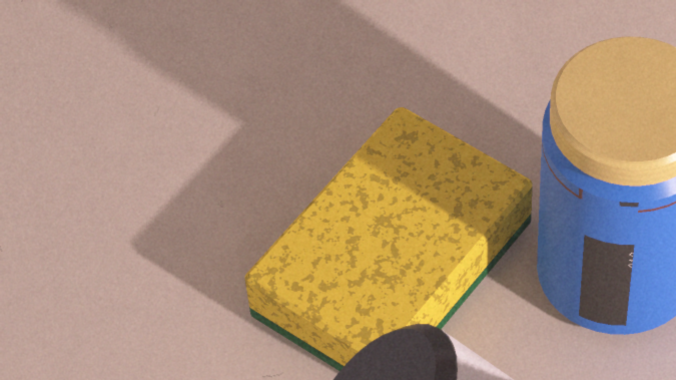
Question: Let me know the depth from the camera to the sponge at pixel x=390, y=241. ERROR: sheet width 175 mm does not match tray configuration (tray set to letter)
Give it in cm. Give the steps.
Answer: Real size ~ 7.6 cm
Edge pixels: (324, 187), (457, 308)
Apparent size = sqrt((457 - 324)**2 + (308 - 187)**2) = 180 px
Focal length ~ 2270 px
Distance = focal length * real size / apparent size = 2270 * 7.6 / 180 = 95.8 cm
